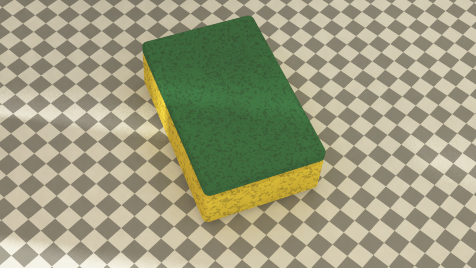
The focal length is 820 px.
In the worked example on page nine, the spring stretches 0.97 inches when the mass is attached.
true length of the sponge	3.5 inches
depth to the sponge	14.2 inches
